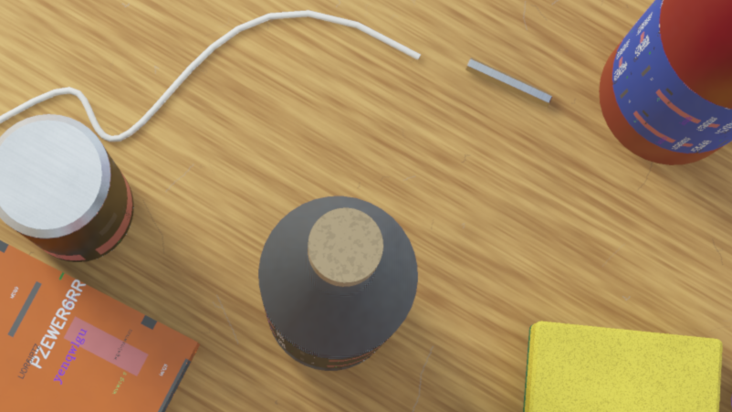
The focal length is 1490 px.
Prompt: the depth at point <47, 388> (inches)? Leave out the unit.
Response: 33.7

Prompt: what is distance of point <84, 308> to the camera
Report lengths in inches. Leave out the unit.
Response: 34

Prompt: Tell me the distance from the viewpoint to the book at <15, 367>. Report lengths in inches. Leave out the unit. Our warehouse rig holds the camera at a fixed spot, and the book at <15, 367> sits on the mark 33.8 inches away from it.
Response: 33.8

